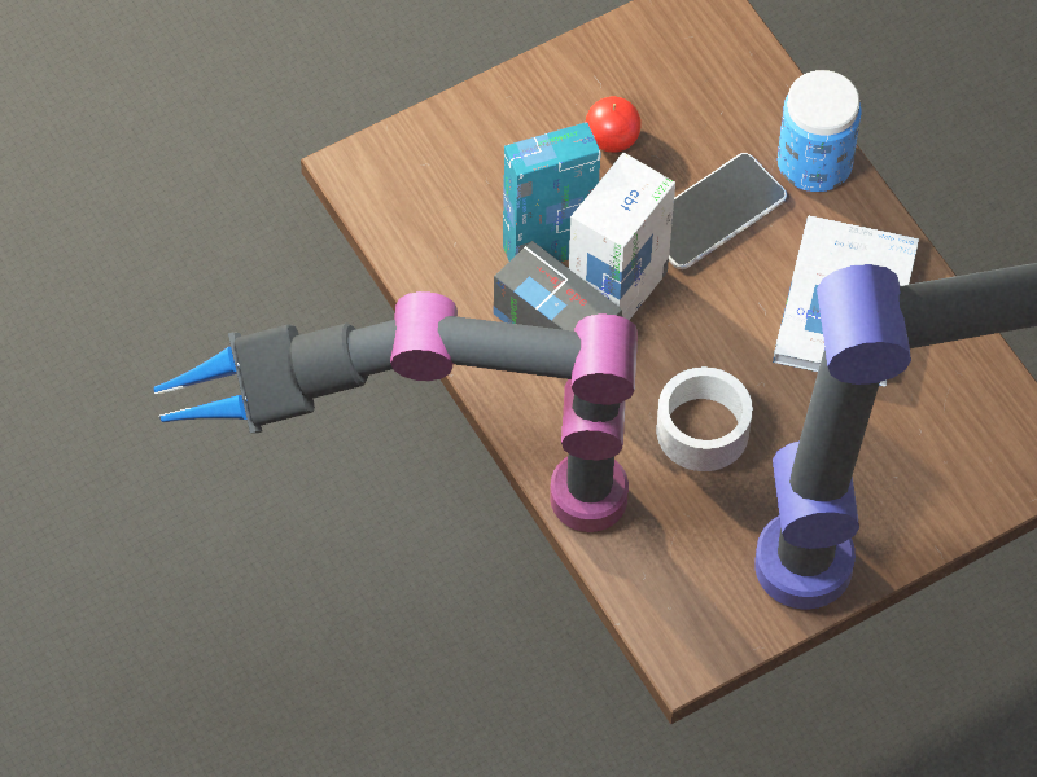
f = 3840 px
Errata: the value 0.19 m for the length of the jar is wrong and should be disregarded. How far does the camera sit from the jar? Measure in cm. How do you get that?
True size ~ 13.5 cm
Endpoints: (811, 191), (827, 71)
Size in pixels = sqrt((827 - 811)**2 + (191 - 71)**2) = 121 px
Distance = focal length * true size / size in pixels = 3840 * 13.5 / 121 = 428.4 cm
